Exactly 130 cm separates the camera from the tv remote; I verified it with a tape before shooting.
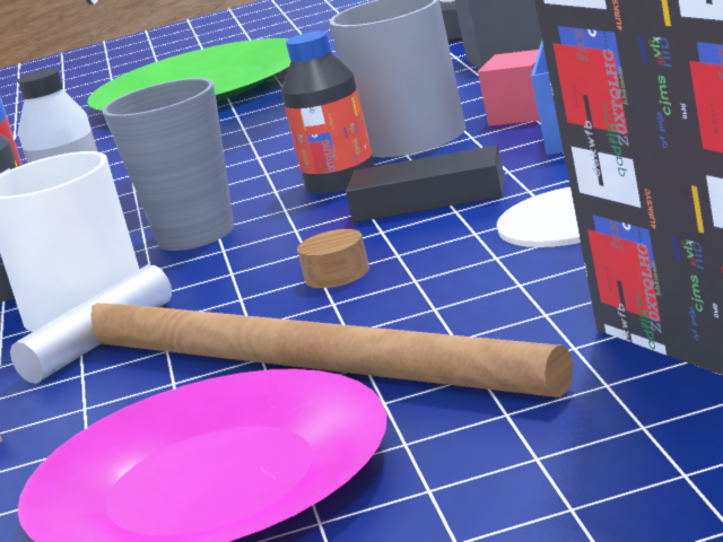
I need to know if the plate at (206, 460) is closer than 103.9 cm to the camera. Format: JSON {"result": true}
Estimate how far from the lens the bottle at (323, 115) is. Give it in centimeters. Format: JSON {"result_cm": 113.2}
